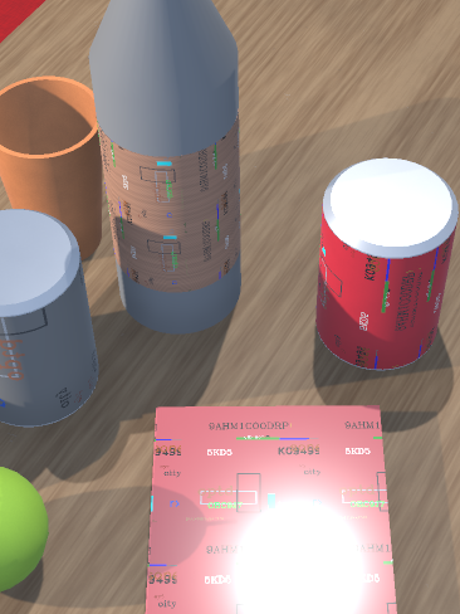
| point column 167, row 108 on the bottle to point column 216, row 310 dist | 17.1 centimeters |
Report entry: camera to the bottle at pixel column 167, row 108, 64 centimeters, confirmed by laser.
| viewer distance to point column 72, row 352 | 71 centimeters |
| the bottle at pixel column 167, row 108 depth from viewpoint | 64 centimeters |
